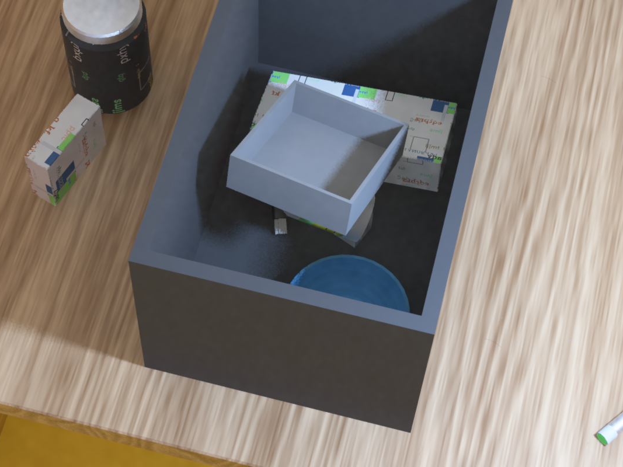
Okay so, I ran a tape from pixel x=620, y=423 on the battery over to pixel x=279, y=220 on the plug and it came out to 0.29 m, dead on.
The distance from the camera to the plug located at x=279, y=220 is 1.16 m.
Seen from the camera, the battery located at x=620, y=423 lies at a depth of 1.1 m.
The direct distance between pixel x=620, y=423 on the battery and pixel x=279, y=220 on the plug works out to 0.29 m.
